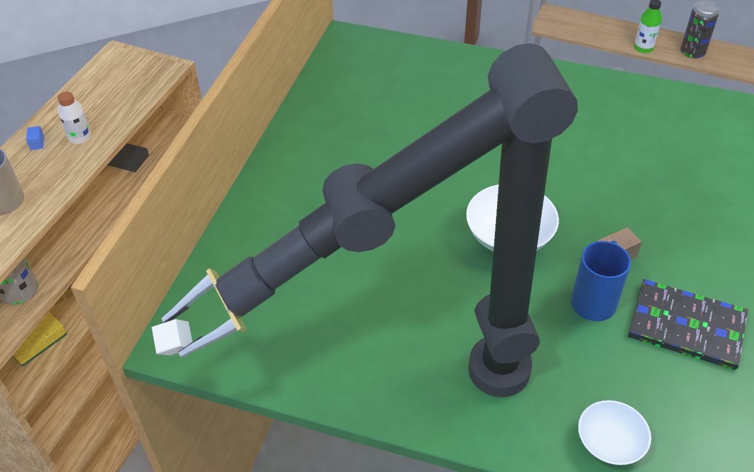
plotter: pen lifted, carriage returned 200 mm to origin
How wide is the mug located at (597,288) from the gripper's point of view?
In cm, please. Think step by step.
Depth ≈ 136.4 cm
Edge pixels: (577, 273), (623, 286)
Span in pixels = sqrt((623 - 577)^2 + (286 - 273)^2) = 48 px
Focal length ≈ 860 px
Physical span = depth * span in pixels / focal length = 136.4 * 48 / 860 = 7.6 cm
